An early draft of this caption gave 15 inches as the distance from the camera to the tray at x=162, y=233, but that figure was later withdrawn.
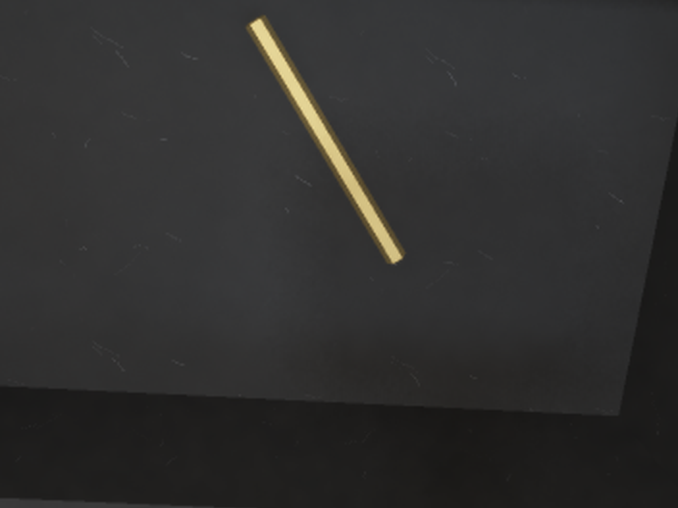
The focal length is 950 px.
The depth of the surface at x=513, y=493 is 7 inches.
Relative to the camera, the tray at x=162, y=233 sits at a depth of 8 inches.
